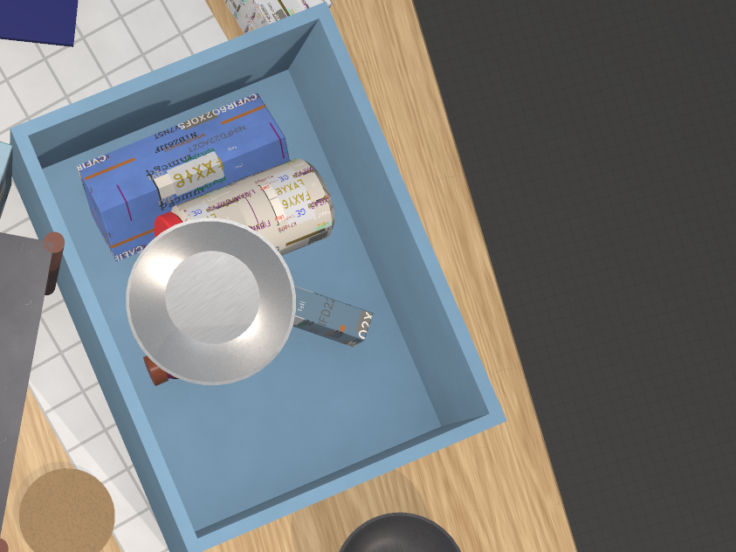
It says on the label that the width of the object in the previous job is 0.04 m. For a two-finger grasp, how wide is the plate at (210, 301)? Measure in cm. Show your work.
Depth ≈ 202.2 cm
Opposite edges: (126, 301), (295, 301)
Span in the image = 295 - 126 = 169 px
Focal length ≈ 2270 px
Real span = depth × span in the image / focal length = 202.2 × 169 / 2270 = 15.1 cm
